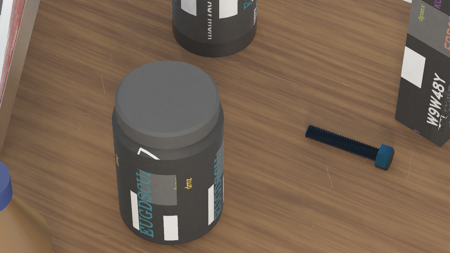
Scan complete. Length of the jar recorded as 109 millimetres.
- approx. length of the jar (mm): 109
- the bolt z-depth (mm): 841
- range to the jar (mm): 739
